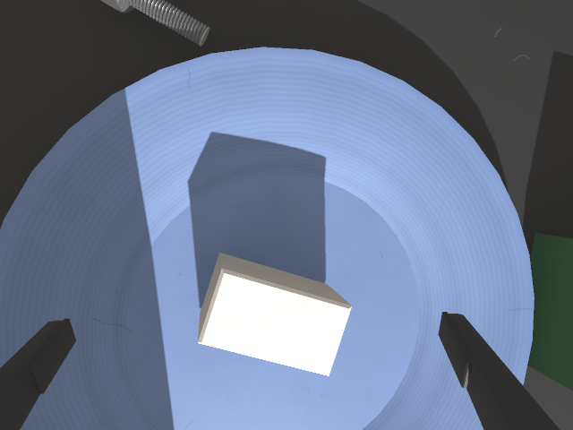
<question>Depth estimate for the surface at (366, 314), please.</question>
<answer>Approximately 183 millimeters.</answer>
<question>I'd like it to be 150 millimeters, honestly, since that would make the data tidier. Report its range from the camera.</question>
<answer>Depth: 183 millimeters.</answer>
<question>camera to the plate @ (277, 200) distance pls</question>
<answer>Approximately 173 millimeters.</answer>
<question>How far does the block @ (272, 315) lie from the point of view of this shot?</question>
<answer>That's 140 millimeters.</answer>
